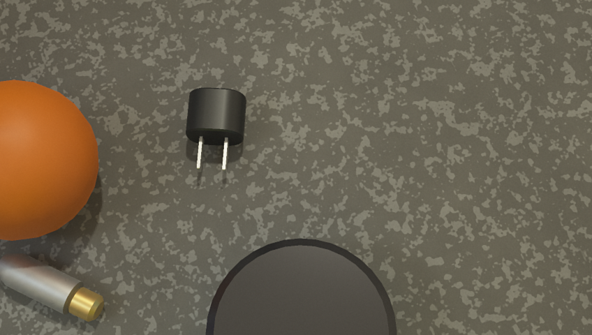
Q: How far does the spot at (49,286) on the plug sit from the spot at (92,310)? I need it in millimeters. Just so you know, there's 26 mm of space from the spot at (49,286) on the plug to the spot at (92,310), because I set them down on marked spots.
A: 26
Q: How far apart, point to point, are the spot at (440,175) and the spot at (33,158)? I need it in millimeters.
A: 221
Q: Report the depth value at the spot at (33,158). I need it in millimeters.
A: 365
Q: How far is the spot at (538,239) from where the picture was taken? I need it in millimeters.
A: 424
